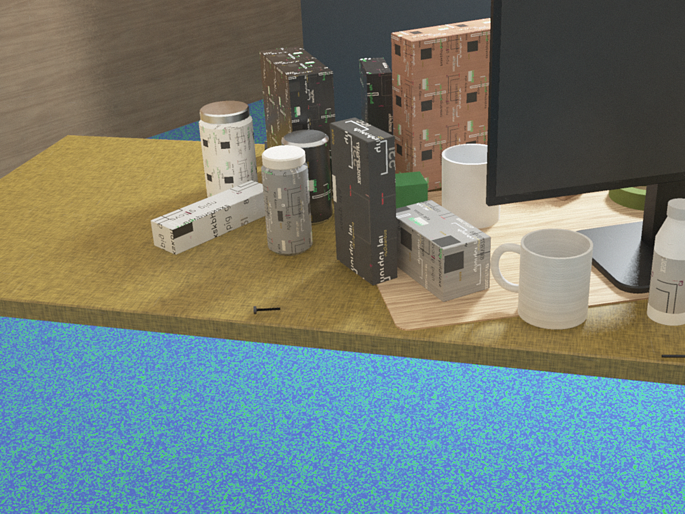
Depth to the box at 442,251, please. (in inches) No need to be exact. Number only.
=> 43
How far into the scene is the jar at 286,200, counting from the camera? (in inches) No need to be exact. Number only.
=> 47
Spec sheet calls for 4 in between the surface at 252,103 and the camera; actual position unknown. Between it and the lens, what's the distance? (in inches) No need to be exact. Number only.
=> 156
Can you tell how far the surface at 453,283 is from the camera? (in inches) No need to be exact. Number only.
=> 44
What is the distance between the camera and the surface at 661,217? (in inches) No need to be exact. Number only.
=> 46
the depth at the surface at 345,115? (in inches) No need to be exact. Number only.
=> 113
